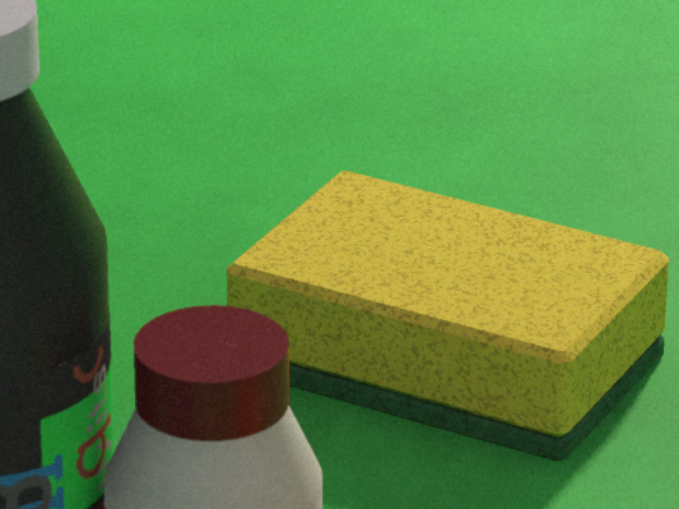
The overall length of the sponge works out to 10.4 centimeters.
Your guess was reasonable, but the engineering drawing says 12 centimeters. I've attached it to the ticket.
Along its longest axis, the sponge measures 12 centimeters.
